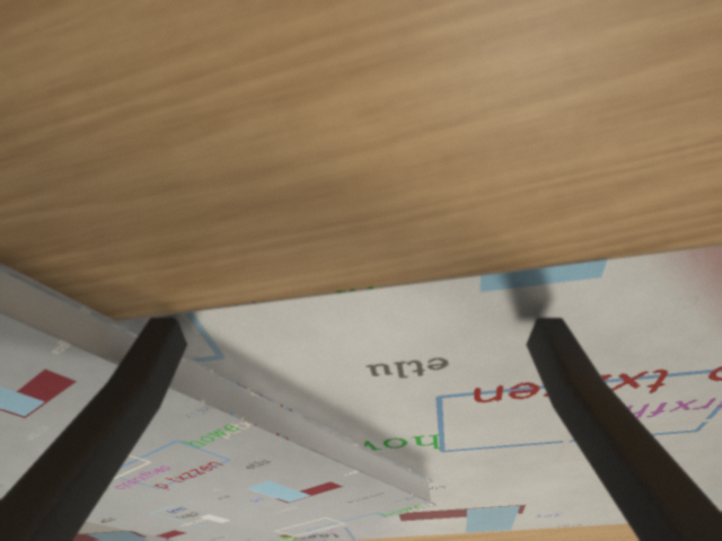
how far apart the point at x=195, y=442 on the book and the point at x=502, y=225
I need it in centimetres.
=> 13.2 centimeters
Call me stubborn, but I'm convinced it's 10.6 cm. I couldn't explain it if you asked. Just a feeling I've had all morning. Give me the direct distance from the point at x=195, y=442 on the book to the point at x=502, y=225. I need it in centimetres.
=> 13.2 centimeters
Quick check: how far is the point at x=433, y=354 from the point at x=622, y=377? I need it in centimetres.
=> 7.2 centimeters
